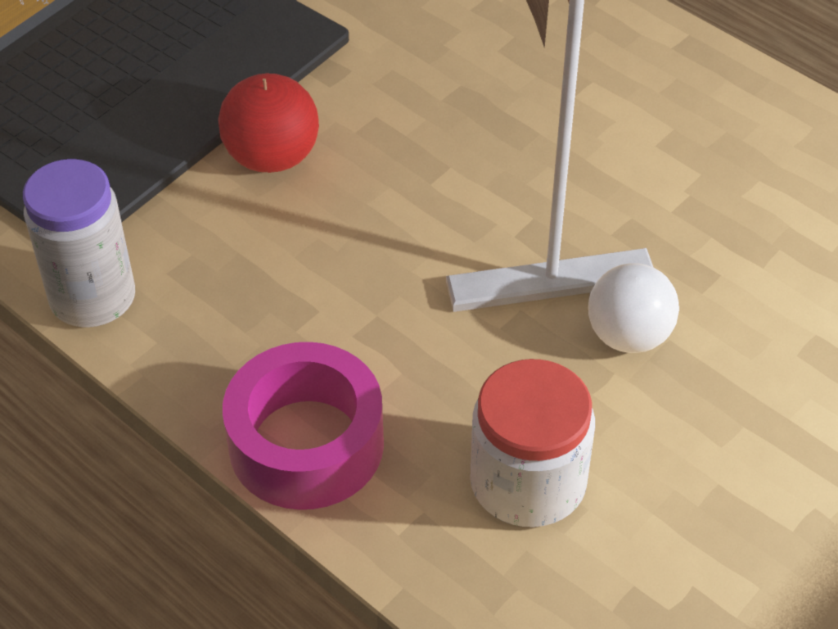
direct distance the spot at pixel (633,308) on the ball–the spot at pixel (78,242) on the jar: 15.8 in
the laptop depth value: 54.7 in
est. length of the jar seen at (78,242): 5.1 in
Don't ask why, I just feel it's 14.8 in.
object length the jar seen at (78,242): 5.1 in
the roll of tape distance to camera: 46.1 in
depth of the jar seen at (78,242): 45.4 in
